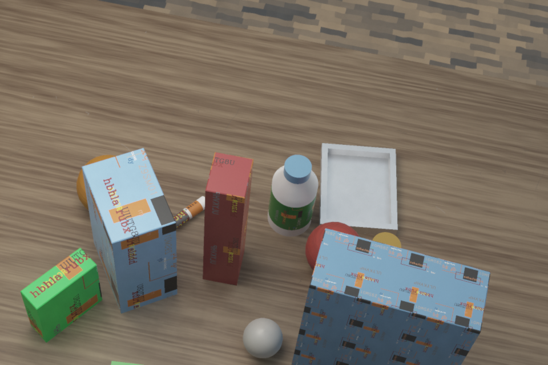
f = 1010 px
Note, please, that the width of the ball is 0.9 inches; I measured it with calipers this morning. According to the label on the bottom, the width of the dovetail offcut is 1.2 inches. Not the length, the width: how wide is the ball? 0.9 inches
